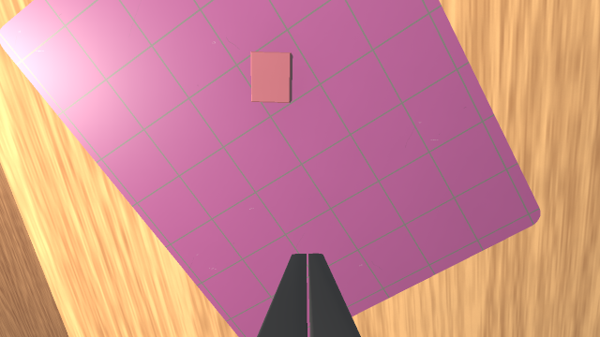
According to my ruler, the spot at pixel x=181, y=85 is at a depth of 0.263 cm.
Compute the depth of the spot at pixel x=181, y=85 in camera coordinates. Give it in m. 0.263 cm can't be right. It looks like about 0.263 m.
